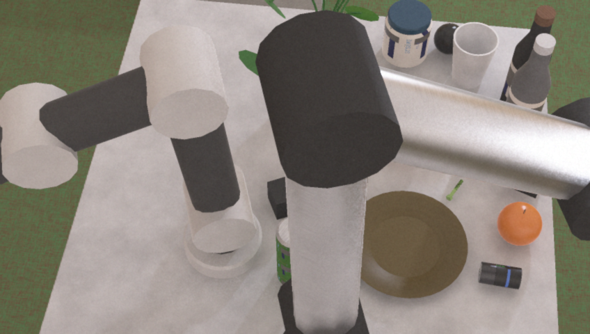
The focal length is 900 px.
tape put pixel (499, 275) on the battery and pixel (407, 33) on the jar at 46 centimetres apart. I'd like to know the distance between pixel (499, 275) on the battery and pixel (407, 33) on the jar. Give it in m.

0.46

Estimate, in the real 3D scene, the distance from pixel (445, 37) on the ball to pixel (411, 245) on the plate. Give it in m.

0.415

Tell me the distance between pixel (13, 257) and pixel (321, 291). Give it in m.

1.547

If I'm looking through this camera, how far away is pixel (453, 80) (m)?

1.624

